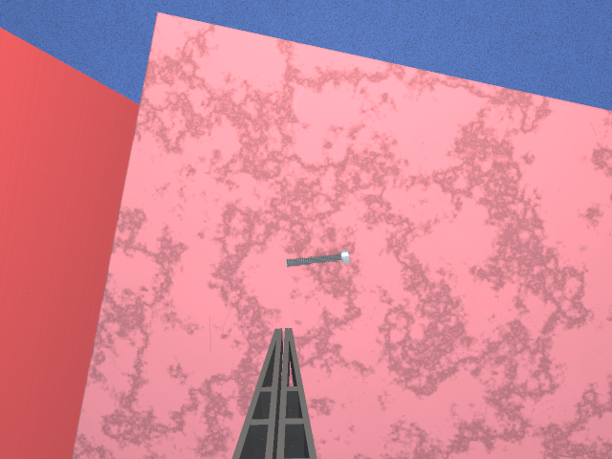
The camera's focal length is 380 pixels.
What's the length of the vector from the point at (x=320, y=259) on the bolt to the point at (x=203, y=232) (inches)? approx. 4.3 inches
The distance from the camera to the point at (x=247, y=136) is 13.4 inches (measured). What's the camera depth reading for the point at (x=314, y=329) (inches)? approx. 13.7 inches
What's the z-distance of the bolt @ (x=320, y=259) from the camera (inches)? approx. 13.2 inches
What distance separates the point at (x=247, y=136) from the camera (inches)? 13.4 inches
